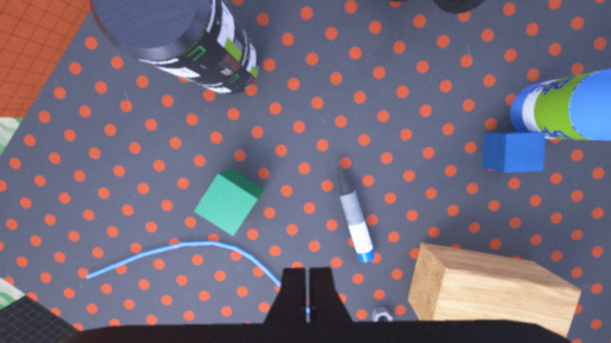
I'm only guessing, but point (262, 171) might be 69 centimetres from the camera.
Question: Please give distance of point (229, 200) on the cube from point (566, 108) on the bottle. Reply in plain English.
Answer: 25.2 centimetres or so.

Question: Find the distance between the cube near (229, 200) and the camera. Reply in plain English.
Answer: The camera is 23.4 centimetres from the cube near (229, 200).

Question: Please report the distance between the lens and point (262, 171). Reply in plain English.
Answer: It's roughly 26.8 centimetres from the lens.

